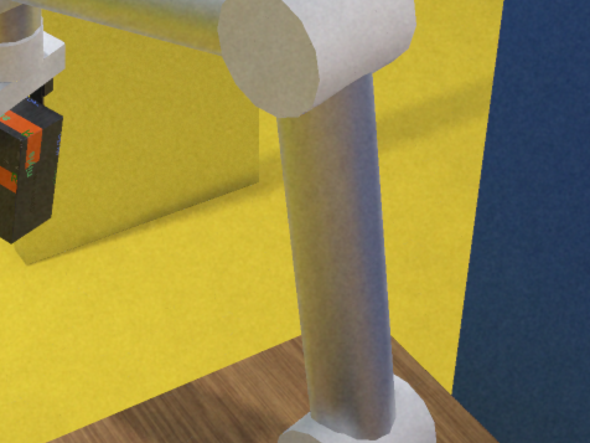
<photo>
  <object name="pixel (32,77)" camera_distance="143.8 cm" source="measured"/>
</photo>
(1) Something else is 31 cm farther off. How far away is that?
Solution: 174.8 cm
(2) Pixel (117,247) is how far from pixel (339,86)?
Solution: roughly 231.1 cm
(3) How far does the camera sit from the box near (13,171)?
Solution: roughly 148.9 cm
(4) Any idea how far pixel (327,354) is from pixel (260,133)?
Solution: roughly 254.4 cm
